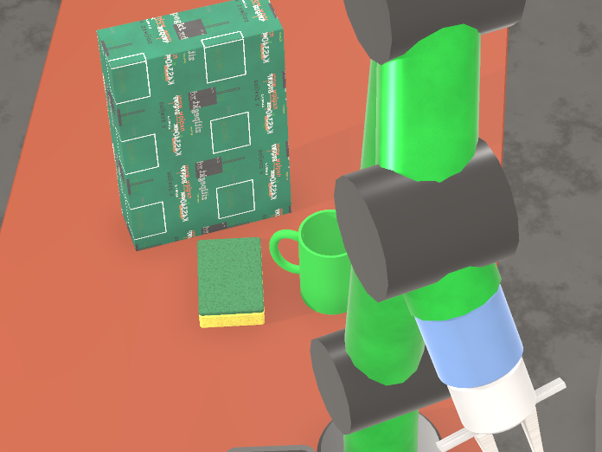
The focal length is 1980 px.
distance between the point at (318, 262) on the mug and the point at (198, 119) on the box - 0.2m
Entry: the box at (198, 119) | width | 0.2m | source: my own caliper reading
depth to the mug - 2.22m
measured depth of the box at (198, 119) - 2.22m
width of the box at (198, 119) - 0.2m
